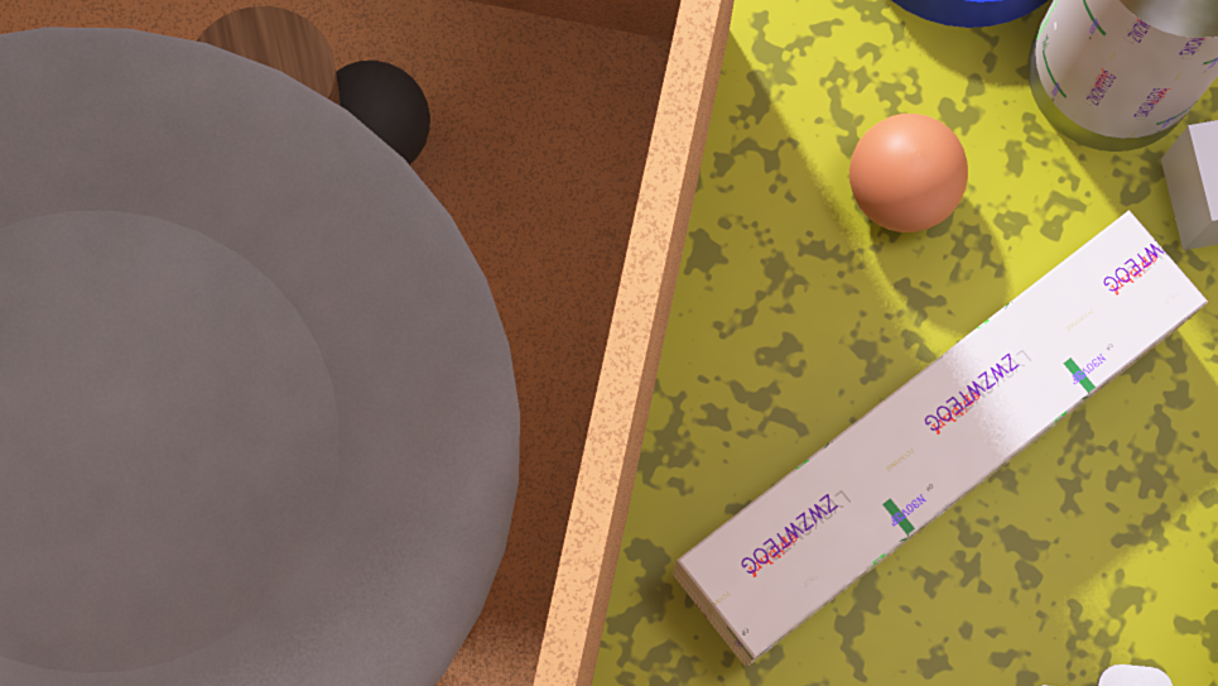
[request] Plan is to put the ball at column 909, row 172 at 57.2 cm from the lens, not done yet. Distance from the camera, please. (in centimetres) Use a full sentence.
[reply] Along the camera's viewing axis, the ball at column 909, row 172 is 71.8 cm out.
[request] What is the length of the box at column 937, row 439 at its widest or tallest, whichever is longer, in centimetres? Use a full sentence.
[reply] The span of the box at column 937, row 439 along its longest direction is 20.6 cm.
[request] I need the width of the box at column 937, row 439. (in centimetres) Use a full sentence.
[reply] The span of the box at column 937, row 439 from edge to edge is 4.3 cm.
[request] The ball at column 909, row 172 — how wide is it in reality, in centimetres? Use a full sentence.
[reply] The ball at column 909, row 172 measures 4.2 cm across.
